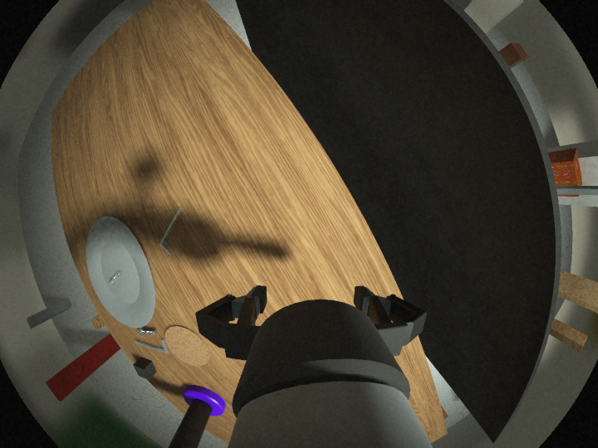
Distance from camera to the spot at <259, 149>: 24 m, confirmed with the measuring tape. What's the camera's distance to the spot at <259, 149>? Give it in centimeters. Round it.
24 m can't be right. It looks like about 24cm.
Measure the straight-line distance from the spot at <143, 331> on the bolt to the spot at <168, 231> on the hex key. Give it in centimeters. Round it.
approximately 20cm
